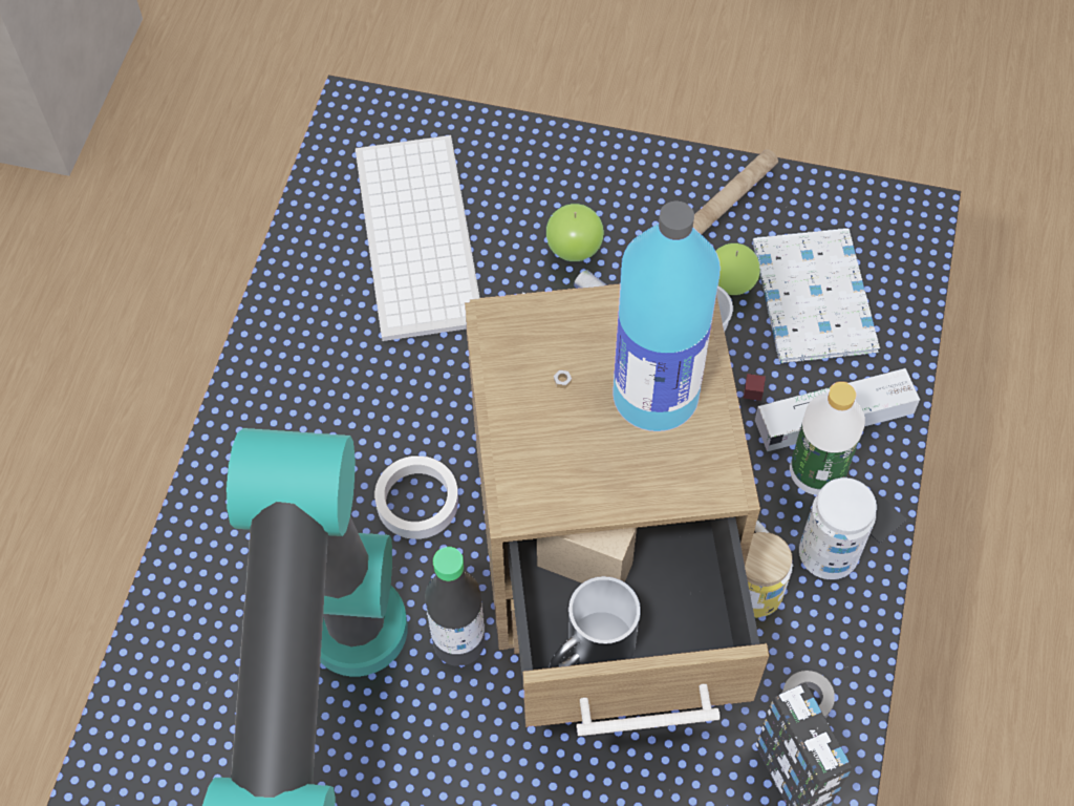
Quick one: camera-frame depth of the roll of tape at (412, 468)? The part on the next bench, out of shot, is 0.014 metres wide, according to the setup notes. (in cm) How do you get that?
Physical size ≈ 9.7 cm
Edge pixels: (376, 497), (457, 497)
Size in pixels = 457 − 376 = 81 px
Focal length ≈ 1620 px
Depth = focal length × physical size ÷ size in pixels = 1620 × 9.7 ÷ 81 = 194.0 cm
